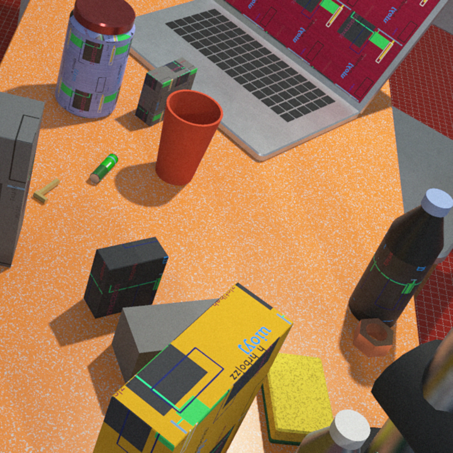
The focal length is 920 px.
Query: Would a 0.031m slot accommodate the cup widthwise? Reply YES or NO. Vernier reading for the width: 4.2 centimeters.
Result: NO
